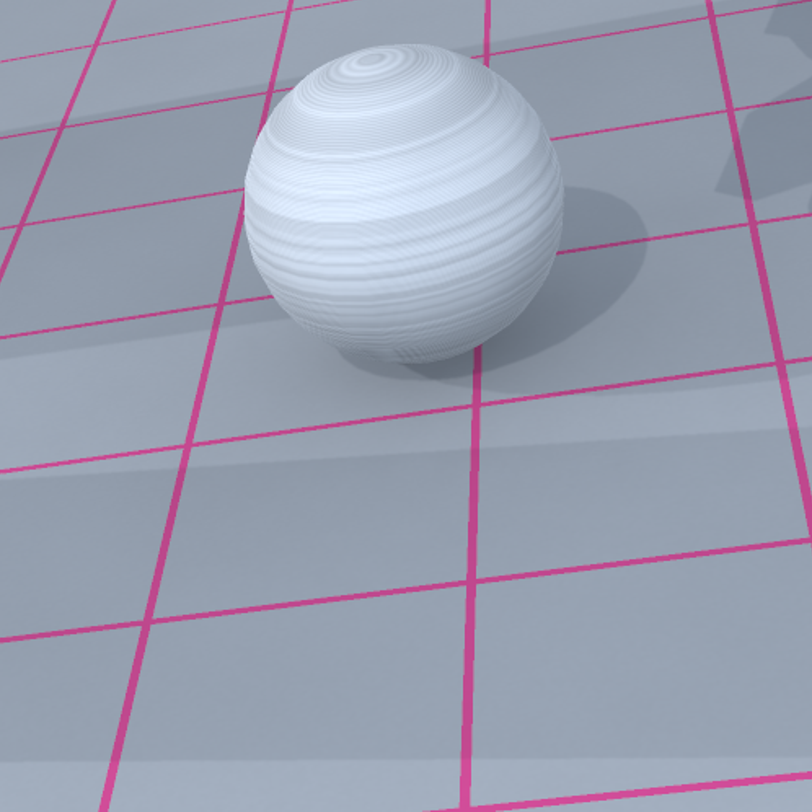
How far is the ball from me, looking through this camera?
0.27 metres
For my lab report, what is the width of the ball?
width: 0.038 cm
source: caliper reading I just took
About 0.038 metres, going by the photo. Is 0.038 cm a typo?
